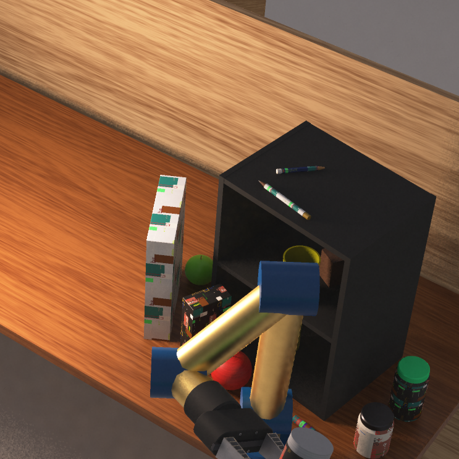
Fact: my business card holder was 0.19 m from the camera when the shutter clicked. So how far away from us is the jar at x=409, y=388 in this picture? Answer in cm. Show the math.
Actual span ≈ 6.3 cm
Edges: (392, 385), (425, 392)
Span in the image = √((425 − 392)² + (392 − 385)²) = 34 px
Focal length ≈ 1360 px
Depth = focal length × actual span / span in the image = 1360 × 6.3 / 34 = 252.0 cm
